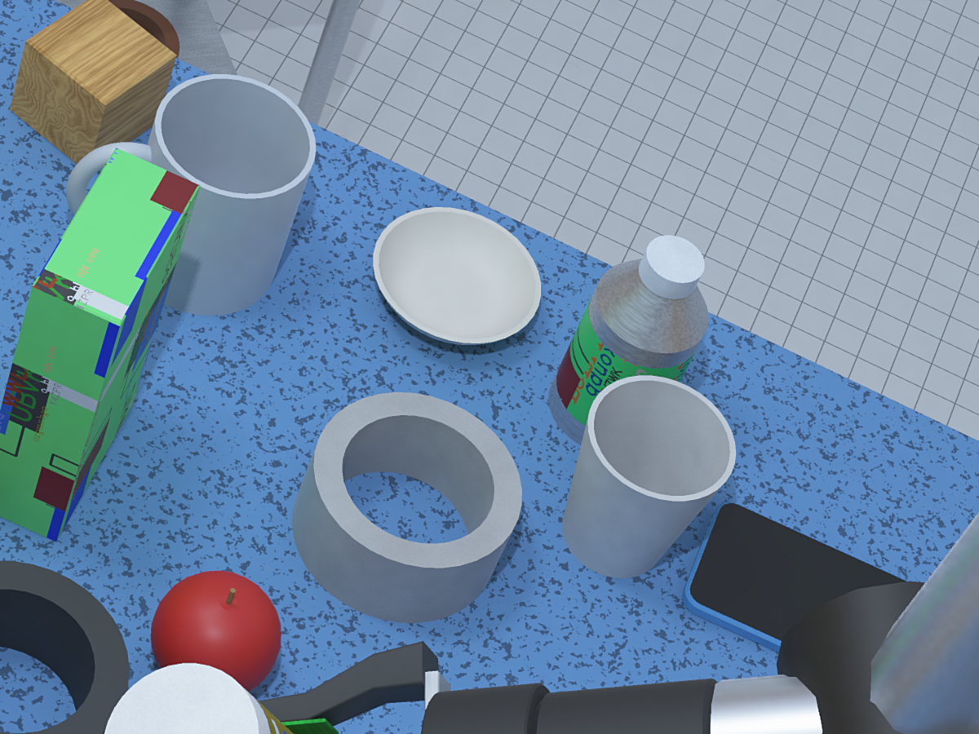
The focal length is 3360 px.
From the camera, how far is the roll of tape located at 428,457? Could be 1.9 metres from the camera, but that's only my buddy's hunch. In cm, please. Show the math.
Real size ≈ 10.1 cm
Opposite edges: (310, 462), (501, 552)
Apparent size = √((501 - 310)² + (552 - 462)²) = 211 px
Depth = focal length × real size / apparent size = 3360 × 10.1 / 211 = 160.8 cm
